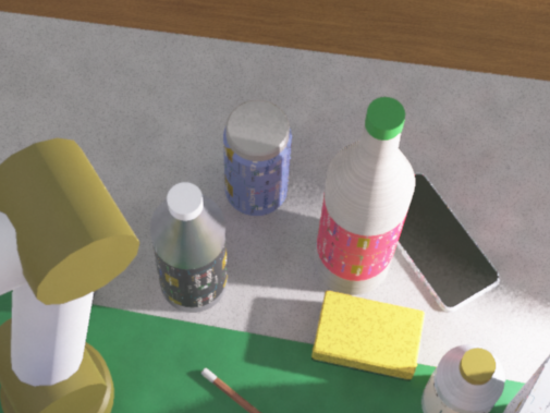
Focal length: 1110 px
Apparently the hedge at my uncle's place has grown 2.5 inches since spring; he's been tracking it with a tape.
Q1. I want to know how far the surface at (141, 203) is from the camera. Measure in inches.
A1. Its depth is about 45.6 inches.

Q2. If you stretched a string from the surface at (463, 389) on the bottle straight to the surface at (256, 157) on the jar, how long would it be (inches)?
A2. Approximately 11 inches.

